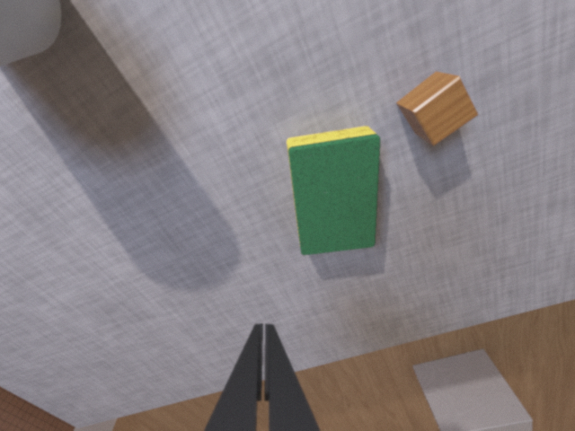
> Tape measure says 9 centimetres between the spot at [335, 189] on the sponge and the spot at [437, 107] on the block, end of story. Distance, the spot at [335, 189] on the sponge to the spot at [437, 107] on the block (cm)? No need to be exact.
In the real scene, the spot at [335, 189] on the sponge and the spot at [437, 107] on the block are separated by 9 centimetres, point to point.
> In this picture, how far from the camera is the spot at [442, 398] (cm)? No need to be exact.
In camera coordinates, the spot at [442, 398] has a depth of 162 centimetres.
